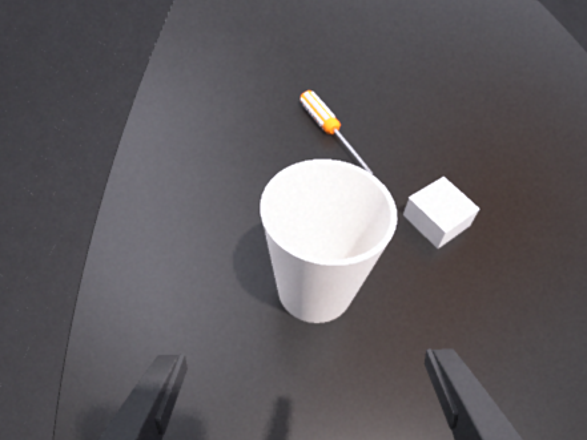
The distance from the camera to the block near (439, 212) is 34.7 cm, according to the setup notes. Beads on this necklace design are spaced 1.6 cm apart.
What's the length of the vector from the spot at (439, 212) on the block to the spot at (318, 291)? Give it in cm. 14.3 cm.
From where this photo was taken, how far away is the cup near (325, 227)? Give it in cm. 31.2 cm.
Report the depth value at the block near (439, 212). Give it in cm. 34.7 cm.
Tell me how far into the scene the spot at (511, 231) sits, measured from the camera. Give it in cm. 36.8 cm.
